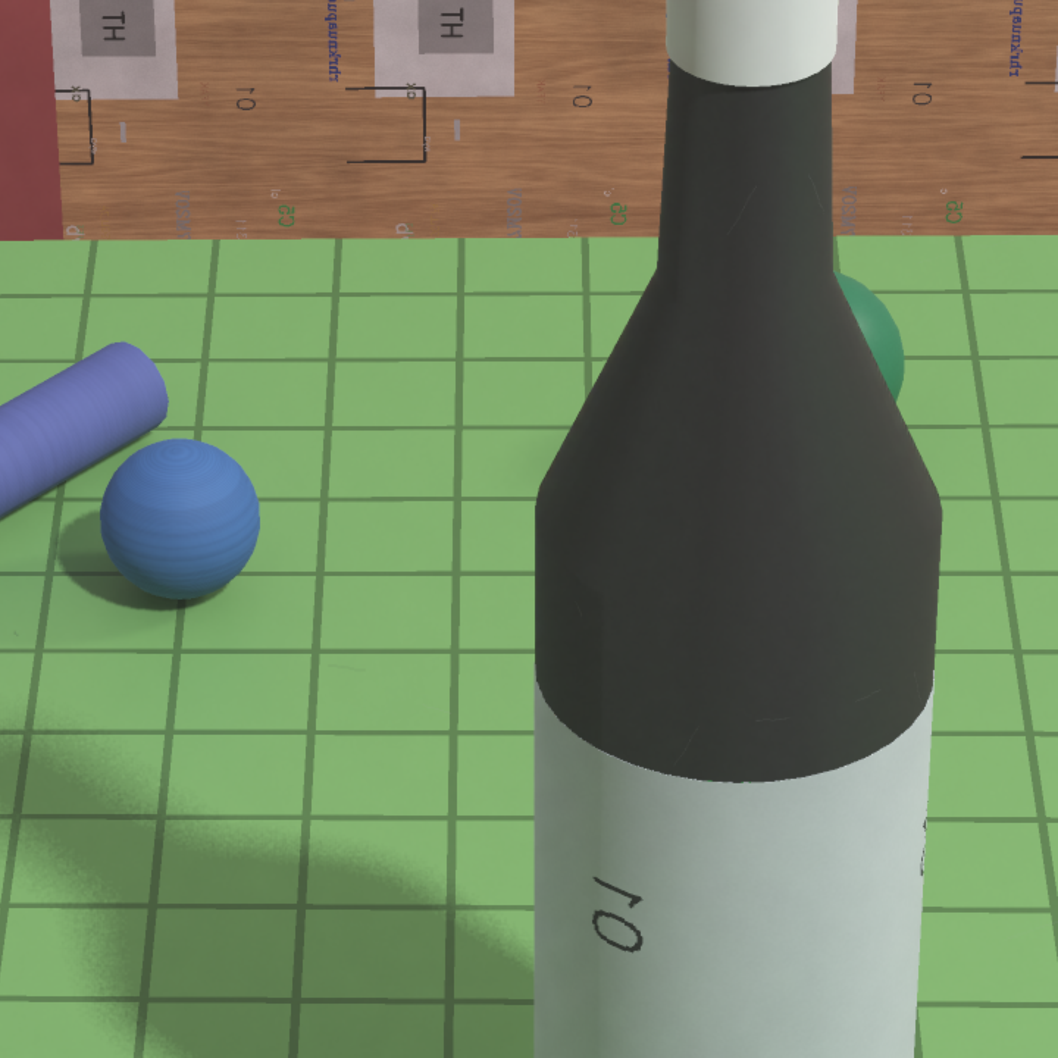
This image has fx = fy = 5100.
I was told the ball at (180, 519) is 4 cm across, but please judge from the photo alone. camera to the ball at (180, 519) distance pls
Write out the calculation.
Real size: about 3.9 cm
Edge pixels: (100, 518), (259, 518)
Size in pixels = 259 - 100 = 159 px
Depth = focal length * real size / size in pixels = 5100 * 3.9 / 159 = 125.1 cm
